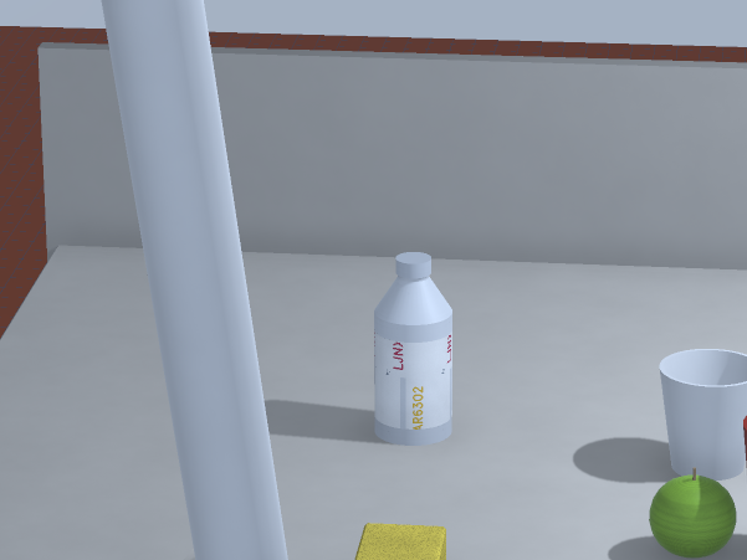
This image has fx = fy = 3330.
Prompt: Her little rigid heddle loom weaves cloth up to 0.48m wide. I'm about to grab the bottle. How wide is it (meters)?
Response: 0.06m

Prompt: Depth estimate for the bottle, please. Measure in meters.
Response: 2.79m

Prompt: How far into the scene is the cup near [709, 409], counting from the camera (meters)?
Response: 2.71m

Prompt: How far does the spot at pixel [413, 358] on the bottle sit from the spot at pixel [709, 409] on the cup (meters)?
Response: 0.25m

